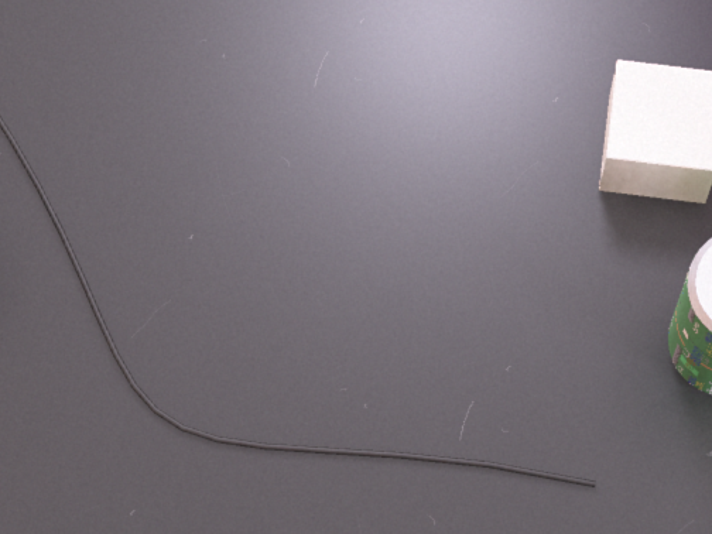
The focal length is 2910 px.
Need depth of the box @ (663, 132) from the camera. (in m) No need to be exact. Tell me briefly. 1.7 m, roughly.
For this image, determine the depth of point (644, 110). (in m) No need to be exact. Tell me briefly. Estimated at 1.7 m.
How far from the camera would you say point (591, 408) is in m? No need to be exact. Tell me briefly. 1.7 m.
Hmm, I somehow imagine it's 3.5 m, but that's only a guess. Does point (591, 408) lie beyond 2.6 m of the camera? No
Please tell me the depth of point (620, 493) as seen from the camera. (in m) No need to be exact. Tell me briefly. Its depth is about 1.7 m.
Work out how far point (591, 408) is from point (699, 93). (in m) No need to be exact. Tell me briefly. Just about 0.2 m.
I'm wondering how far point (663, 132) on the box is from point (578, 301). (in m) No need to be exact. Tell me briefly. About 0.1 m.
